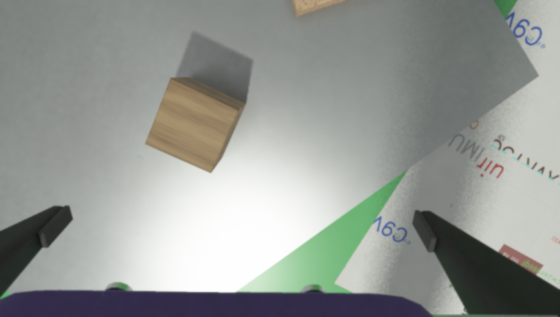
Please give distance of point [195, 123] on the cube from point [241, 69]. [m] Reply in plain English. The Euclidean distance from point [195, 123] on the cube to point [241, 69] measures 0.061 m.
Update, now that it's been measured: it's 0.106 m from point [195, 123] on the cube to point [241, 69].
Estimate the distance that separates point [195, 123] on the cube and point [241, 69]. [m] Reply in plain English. The direct distance between point [195, 123] on the cube and point [241, 69] works out to 0.106 m.
